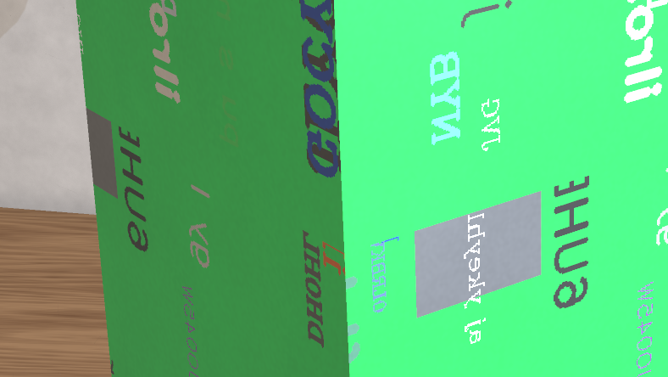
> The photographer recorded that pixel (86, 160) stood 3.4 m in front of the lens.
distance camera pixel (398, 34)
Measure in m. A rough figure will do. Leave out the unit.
0.26
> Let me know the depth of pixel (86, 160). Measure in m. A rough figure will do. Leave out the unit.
3.4
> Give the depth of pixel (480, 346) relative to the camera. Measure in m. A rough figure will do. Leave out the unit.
0.29
